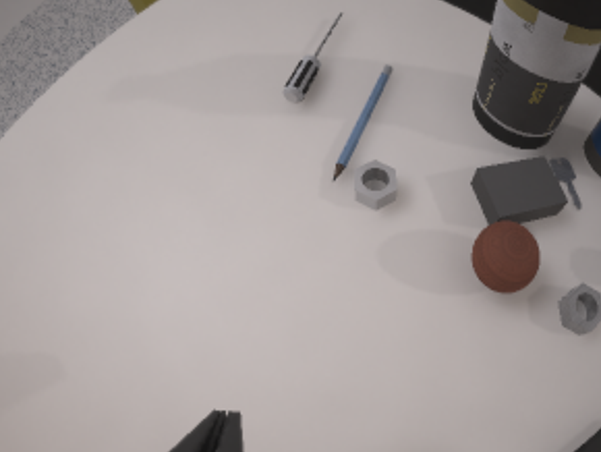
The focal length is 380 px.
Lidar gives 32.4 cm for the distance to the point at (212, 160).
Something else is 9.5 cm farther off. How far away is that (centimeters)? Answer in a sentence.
Going by the figure you gave, it's 41.9 cm.
